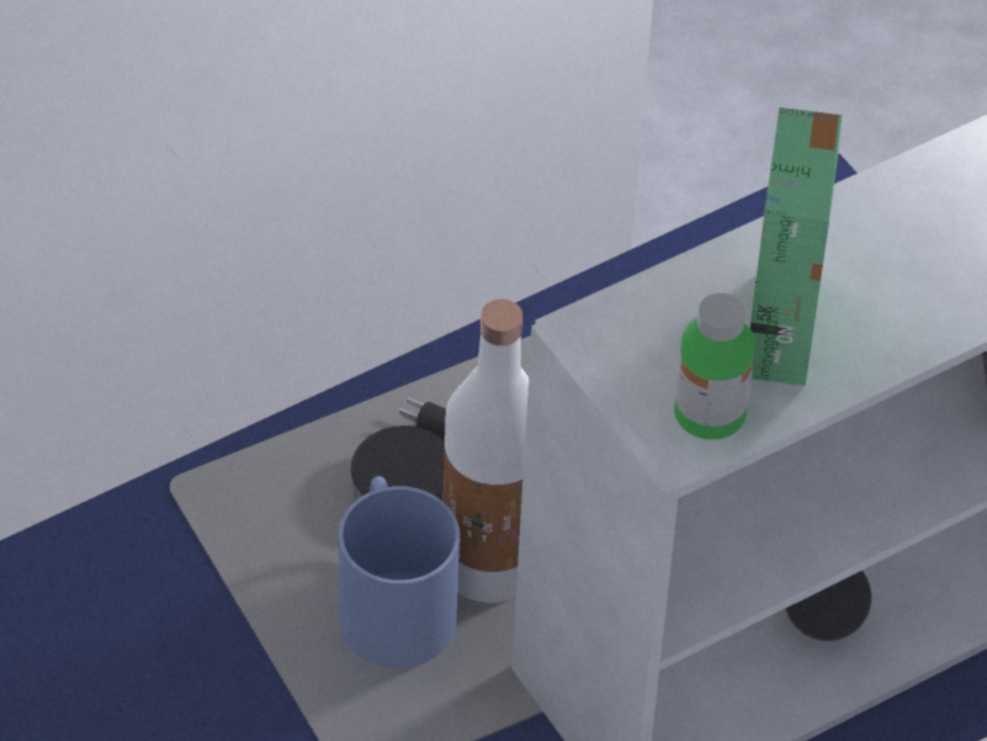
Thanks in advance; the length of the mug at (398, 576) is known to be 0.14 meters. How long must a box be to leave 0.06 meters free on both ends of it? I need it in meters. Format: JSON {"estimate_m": 0.26}
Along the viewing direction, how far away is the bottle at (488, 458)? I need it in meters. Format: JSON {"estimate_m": 2.88}
